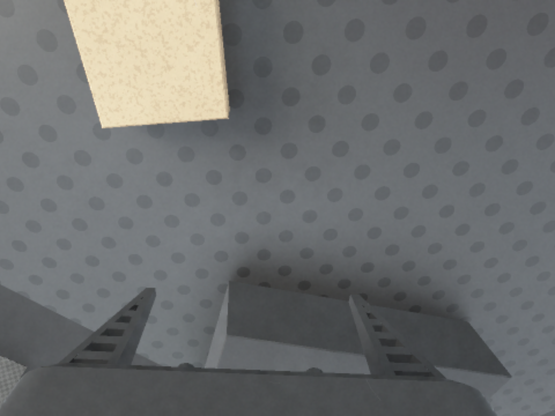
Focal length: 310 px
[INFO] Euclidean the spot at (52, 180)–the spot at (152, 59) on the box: 10.8 centimeters
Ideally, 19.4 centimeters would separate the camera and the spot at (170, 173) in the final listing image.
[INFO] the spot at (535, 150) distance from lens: 20.7 centimeters
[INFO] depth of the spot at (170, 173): 18.7 centimeters
